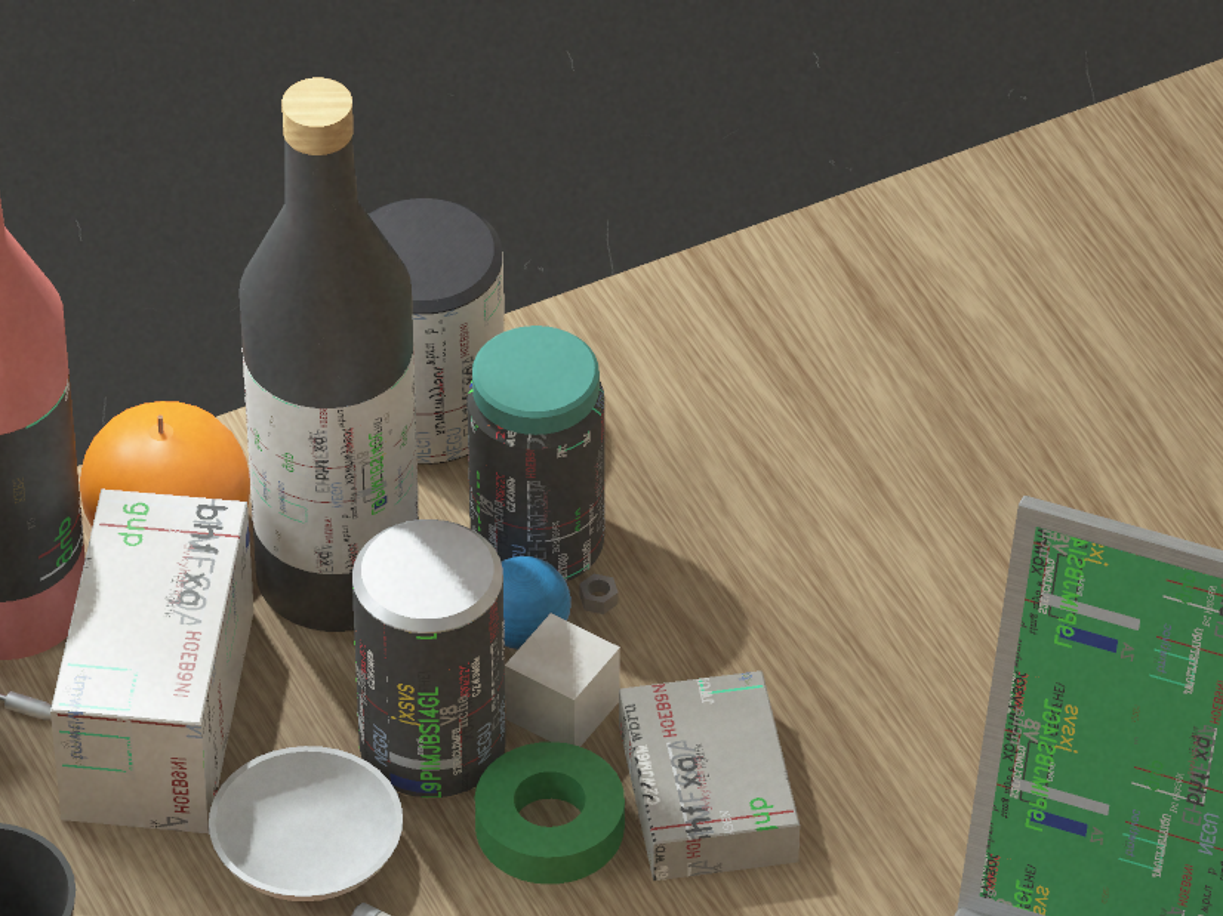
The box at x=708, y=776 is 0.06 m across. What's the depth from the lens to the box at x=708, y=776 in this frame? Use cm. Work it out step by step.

True span = 6.0 cm, as given
Edge pixels: (635, 791), (782, 758)
Span in the image = √((782 - 635)² + (791 - 758)²) = 151 px
Focal length ≈ 6450 px
Distance from the camera = focal length · true span / span in the image = 6450 · 6.0 / 151 = 256.3 cm
